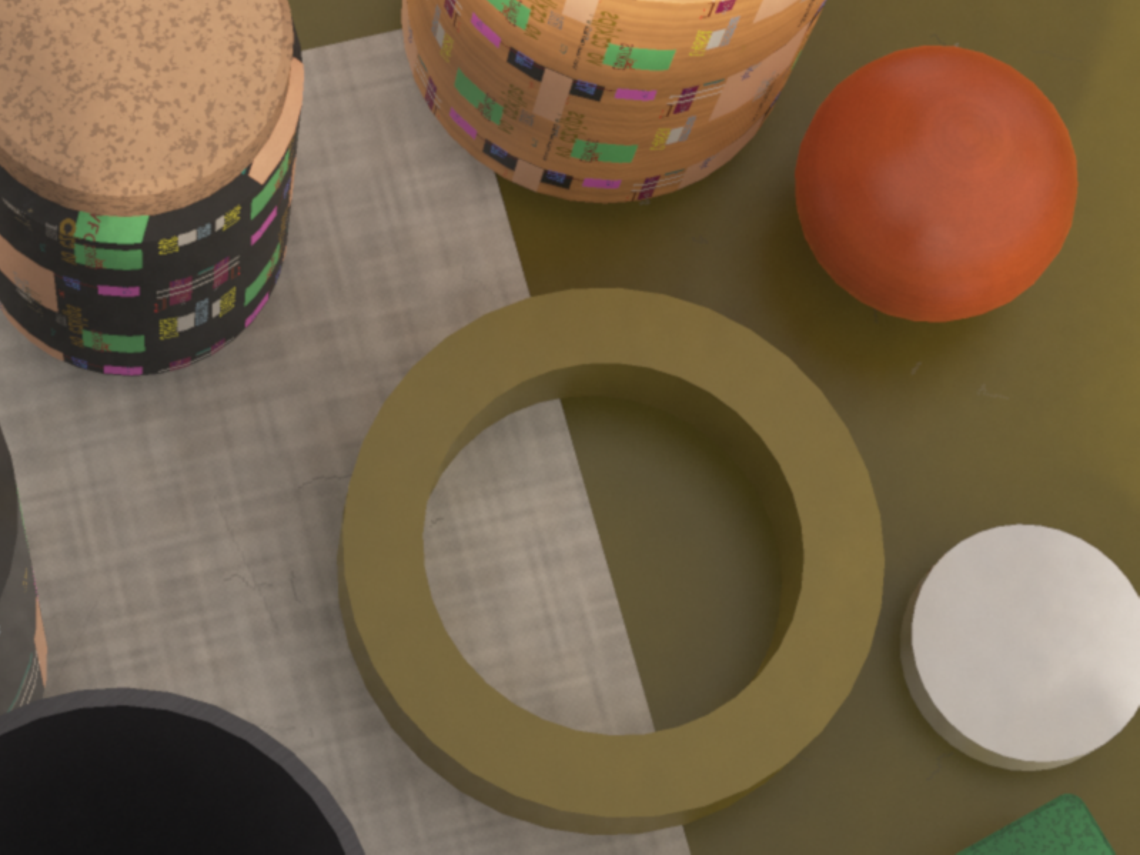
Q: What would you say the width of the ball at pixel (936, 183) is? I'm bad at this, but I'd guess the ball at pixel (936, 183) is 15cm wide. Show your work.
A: Distance ≈ 62.8 cm
Opposite edges: (795, 184), (1076, 184)
Size in pixels = 1076 − 795 = 281 px
Focal length ≈ 3110 px
Physical size = distance × size in pixels / focal length = 62.8 × 281 / 3110 = 5.7 cm
